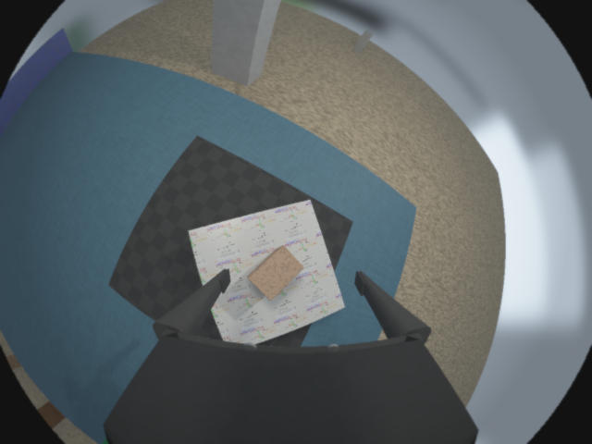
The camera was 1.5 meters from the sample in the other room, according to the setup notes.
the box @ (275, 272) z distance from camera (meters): 0.236
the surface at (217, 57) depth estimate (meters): 1.215
